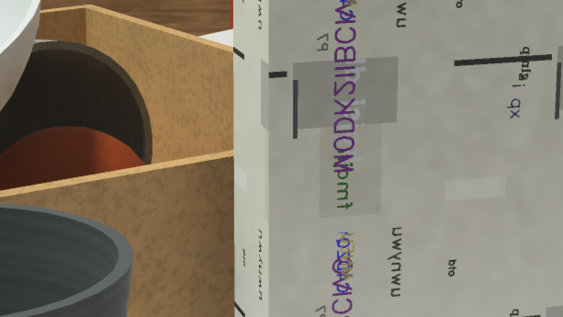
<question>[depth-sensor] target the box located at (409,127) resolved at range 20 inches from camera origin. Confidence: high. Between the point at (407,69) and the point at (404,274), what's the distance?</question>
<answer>2.5 inches.</answer>
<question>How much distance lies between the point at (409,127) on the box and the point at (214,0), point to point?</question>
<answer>125.4 inches.</answer>
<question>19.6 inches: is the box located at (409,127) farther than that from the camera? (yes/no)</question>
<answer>Yes.</answer>
